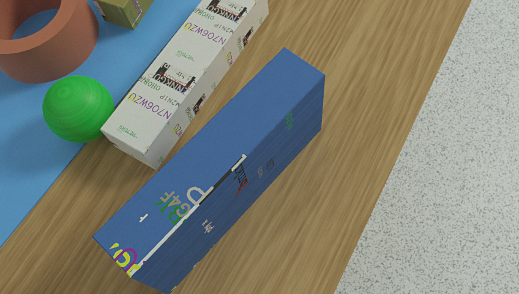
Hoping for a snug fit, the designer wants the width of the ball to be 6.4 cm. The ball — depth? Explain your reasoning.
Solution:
Real span ≈ 5.0 cm
Edge pixels: (46, 93), (105, 121)
Span in the image = sqrt((105 - 46)^2 + (121 - 93)^2) = 65 px
Focal length ≈ 460 px
Depth = focal length * real span / span in the image = 460 * 5.0 / 65 = 35.4 cm
